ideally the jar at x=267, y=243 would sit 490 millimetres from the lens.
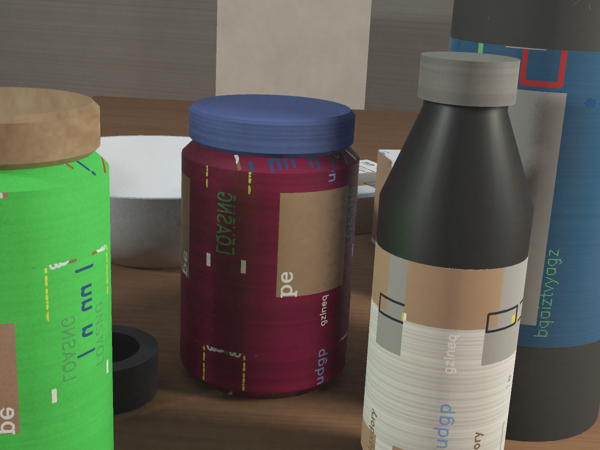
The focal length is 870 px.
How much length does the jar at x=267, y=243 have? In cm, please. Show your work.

Distance from the camera ≈ 36.7 cm
Opposite edges: (268, 398), (271, 94)
Apparent size = √((271 − 268)² + (398 − 94)²) = 304 px
Real size = distance from the camera × apparent size / focal length = 36.7 × 304 / 870 = 12.8 cm
